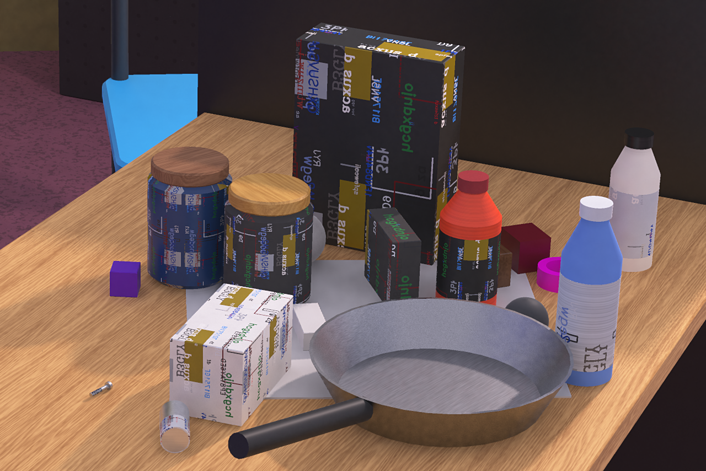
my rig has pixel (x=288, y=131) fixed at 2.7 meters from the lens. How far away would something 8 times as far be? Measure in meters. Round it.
21.6 meters.

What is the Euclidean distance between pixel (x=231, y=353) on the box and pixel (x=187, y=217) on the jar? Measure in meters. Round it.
0.3 meters.

